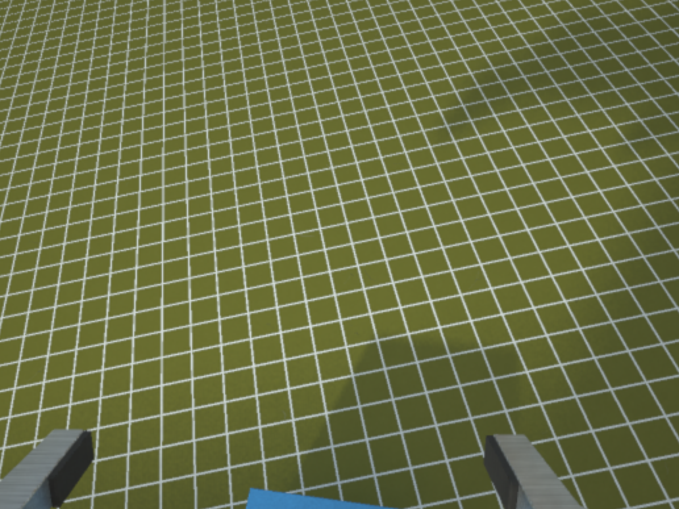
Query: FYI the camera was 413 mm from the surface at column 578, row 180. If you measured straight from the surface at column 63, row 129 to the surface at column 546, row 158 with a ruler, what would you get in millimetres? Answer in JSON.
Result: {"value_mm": 442}
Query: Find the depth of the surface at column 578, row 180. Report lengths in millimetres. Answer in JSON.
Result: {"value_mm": 413}
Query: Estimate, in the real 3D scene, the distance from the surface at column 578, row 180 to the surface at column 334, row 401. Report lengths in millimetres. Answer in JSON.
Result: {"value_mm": 248}
